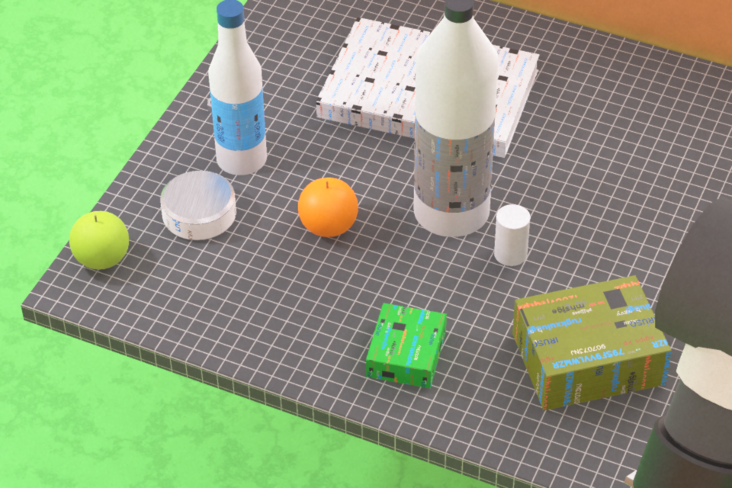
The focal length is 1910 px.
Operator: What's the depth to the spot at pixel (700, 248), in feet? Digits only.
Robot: 4.3
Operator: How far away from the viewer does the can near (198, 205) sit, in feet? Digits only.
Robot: 7.1
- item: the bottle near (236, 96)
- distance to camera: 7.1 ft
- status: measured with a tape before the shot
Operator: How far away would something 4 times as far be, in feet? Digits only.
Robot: 28.4
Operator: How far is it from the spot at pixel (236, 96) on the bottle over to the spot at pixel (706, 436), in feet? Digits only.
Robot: 3.1
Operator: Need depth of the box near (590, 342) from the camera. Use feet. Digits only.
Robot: 6.6
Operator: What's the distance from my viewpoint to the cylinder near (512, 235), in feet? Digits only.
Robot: 6.9
